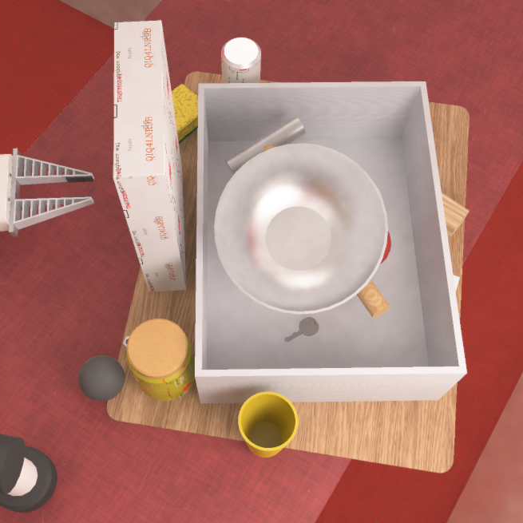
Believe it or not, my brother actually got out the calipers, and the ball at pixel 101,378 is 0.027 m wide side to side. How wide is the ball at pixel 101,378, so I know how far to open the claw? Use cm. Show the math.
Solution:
Real size: about 2.7 cm (given)
Answer: 2.7 cm
